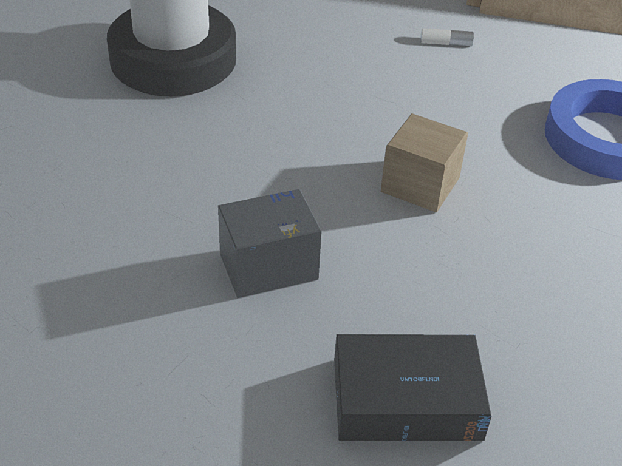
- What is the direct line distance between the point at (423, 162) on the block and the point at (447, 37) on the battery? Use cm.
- 24 cm
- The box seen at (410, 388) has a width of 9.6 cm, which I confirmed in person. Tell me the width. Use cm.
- 9.6 cm
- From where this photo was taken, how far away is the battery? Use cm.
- 93.1 cm
